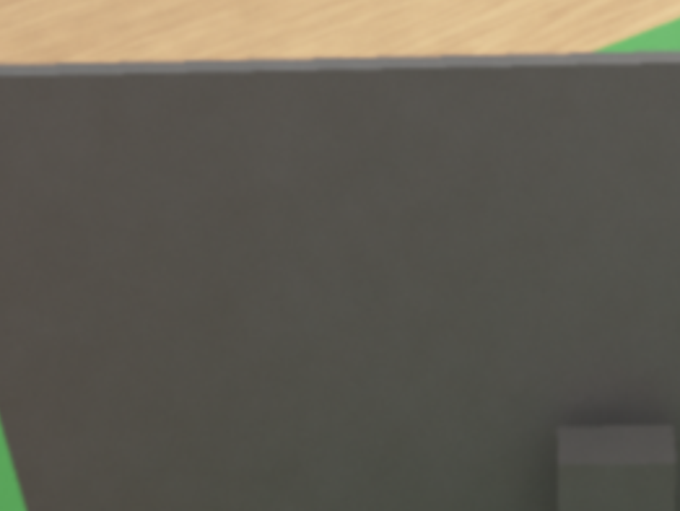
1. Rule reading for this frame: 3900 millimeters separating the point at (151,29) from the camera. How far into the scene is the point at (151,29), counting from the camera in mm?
3900 millimeters.
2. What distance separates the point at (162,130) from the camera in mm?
~988 millimeters.
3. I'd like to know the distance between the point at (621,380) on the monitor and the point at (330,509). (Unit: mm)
~211 millimeters.
